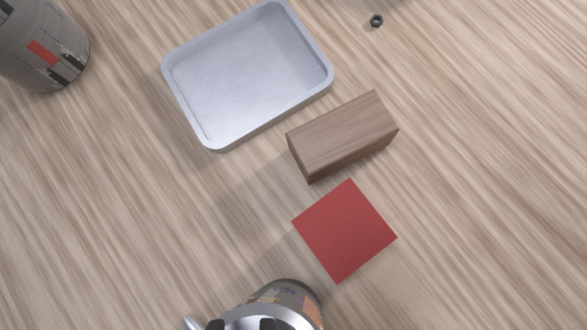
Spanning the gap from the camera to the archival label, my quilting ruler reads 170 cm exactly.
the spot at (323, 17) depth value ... 31.3 cm
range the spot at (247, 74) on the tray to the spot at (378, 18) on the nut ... 12.3 cm
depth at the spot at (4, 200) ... 29 cm
